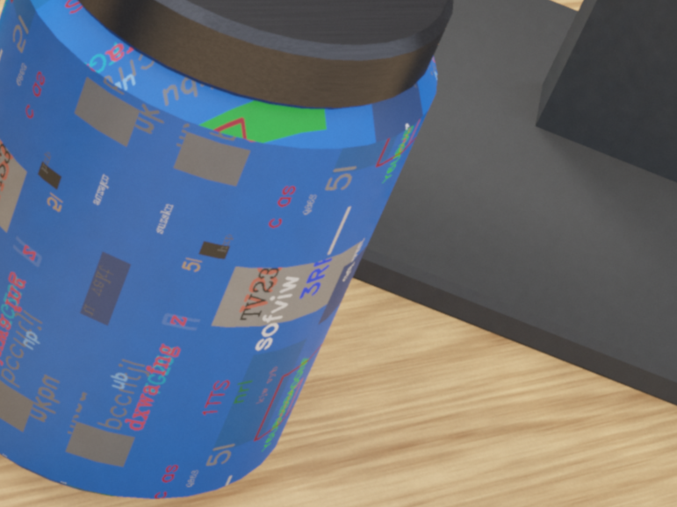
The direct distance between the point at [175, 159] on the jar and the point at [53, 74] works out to 1.1 inches.
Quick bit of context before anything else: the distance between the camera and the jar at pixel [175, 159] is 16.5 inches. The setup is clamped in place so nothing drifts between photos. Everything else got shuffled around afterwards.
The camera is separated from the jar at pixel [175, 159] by 16.5 inches.
